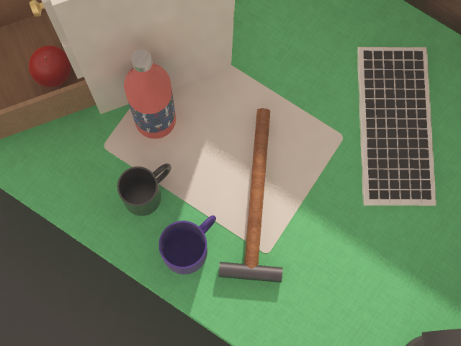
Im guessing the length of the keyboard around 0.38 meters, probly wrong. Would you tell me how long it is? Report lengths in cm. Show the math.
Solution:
Distance from the camera ≈ 150.4 cm
Endpoints: (393, 47), (399, 205)
Apparent size = sqrt((399 - 393)^2 + (205 - 47)^2) = 158 px
Focal length ≈ 820 px
Real size = distance from the camera * apparent size / focal length = 150.4 * 158 / 820 = 29.0 cm
